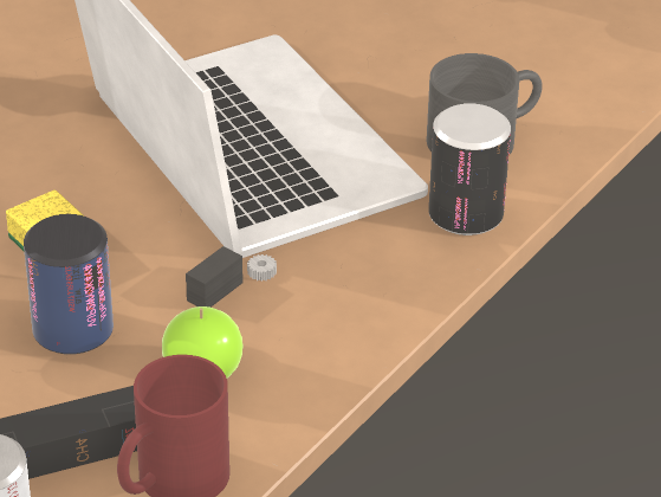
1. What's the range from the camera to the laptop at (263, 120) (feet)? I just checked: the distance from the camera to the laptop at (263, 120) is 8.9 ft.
8.9 ft
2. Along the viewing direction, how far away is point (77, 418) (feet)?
around 7.2 ft
